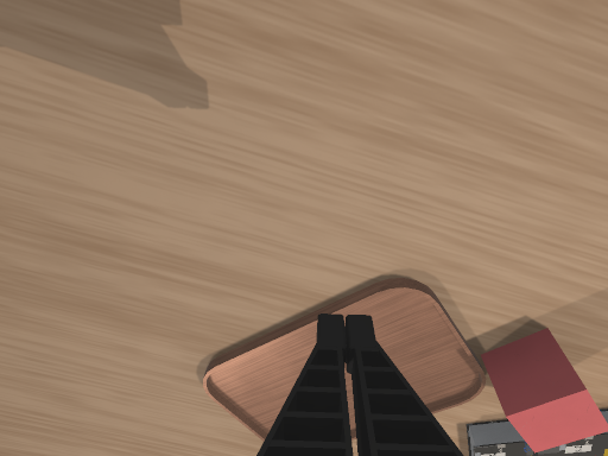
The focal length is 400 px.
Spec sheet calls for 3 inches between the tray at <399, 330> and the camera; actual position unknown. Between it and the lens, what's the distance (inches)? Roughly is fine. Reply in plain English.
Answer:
11 inches from the camera.
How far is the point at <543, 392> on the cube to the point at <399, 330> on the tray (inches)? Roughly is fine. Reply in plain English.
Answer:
4 inches or so.
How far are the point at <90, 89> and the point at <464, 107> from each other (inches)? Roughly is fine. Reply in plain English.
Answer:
It's about 8 inches.
